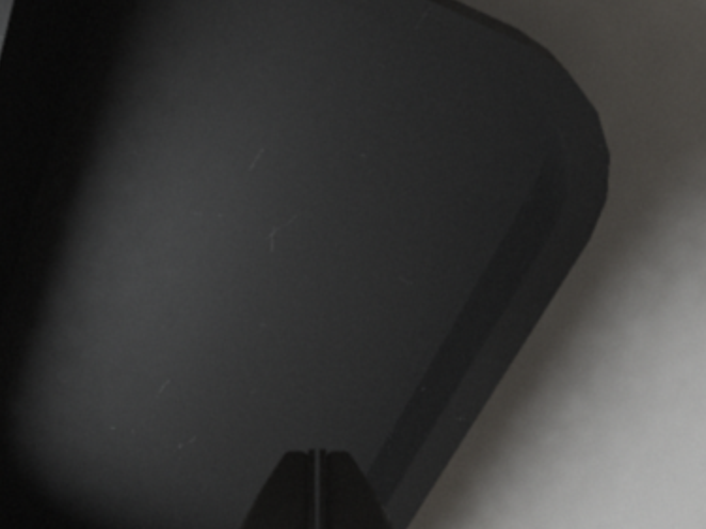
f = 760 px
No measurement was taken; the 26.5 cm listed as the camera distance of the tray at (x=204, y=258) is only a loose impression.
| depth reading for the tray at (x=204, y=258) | 20.6 cm |
